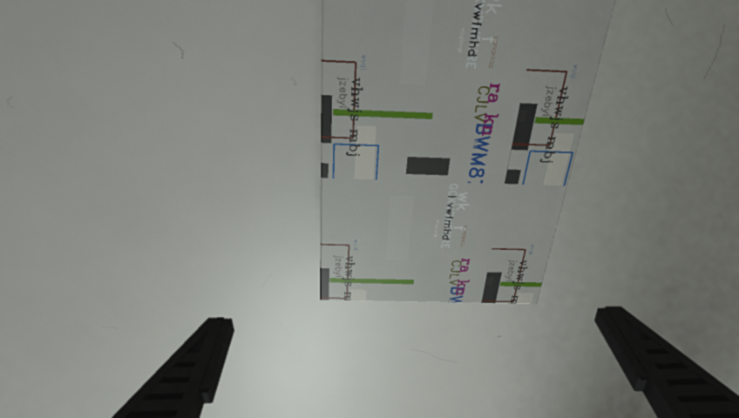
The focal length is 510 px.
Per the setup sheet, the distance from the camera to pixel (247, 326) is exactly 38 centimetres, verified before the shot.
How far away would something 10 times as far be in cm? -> That would be 380 centimetres.
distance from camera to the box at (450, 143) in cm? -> 26.3 centimetres.
